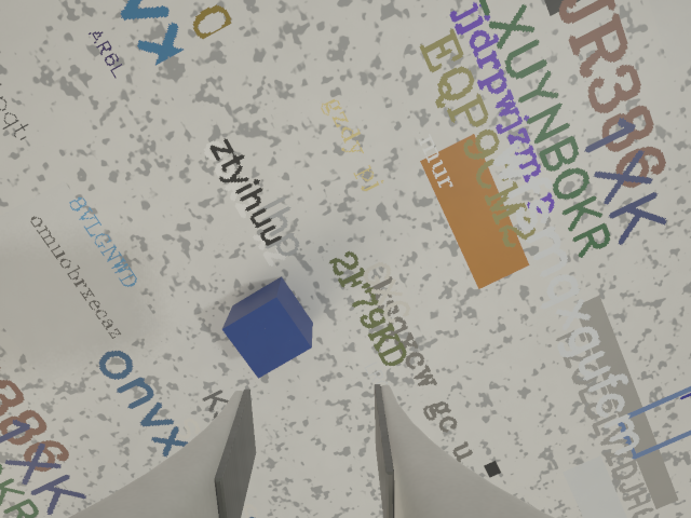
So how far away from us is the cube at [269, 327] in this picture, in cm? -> 25.5 cm
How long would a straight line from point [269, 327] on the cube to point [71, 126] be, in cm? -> 13.6 cm
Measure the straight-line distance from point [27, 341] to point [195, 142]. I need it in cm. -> 14.4 cm
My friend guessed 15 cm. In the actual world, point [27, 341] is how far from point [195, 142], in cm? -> 14.4 cm
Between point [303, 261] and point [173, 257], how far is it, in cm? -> 6.8 cm
